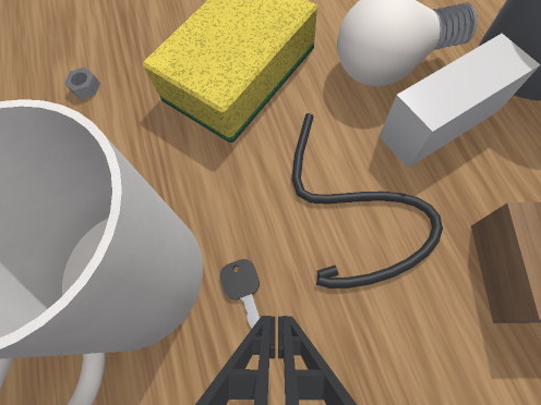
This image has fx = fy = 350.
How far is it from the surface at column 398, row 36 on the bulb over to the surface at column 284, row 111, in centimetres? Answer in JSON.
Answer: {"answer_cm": 8.7}
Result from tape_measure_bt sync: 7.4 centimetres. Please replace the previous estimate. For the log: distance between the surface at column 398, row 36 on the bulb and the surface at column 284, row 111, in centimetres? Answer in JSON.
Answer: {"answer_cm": 7.4}
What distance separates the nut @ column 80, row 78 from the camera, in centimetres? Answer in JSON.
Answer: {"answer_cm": 22.9}
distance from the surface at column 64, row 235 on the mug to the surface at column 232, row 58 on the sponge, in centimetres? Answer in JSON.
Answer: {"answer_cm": 12.7}
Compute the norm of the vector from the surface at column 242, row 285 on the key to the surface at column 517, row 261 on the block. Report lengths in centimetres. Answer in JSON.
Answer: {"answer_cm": 12.2}
